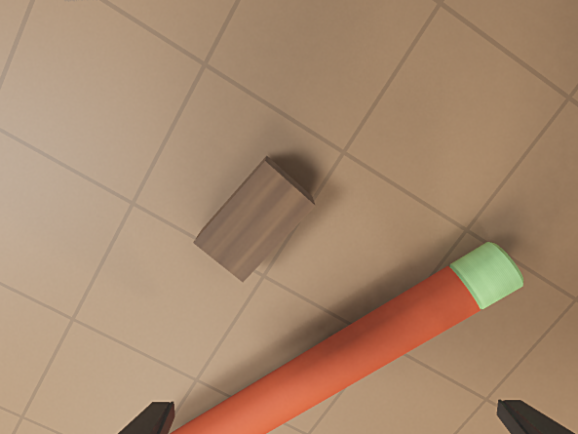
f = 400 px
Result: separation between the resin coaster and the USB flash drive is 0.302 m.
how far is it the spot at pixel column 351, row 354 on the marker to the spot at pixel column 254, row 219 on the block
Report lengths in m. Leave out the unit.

0.05

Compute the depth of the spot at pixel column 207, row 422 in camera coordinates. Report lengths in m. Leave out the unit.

0.128

